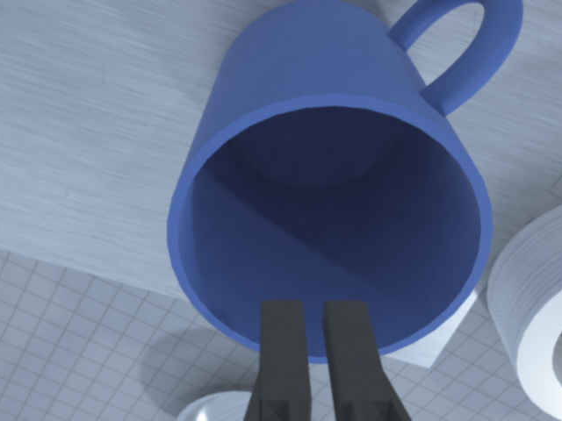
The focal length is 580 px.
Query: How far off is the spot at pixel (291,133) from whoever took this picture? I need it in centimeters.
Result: 26
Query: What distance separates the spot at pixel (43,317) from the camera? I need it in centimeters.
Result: 32.6
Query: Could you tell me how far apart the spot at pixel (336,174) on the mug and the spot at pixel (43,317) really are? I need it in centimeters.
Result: 18.8
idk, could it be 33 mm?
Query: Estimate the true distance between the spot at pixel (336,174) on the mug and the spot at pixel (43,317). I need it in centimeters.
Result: 18.8
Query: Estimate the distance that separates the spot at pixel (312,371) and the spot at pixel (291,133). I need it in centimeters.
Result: 15.4
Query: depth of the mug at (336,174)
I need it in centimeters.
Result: 27
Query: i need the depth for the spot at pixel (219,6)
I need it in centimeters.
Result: 23.7
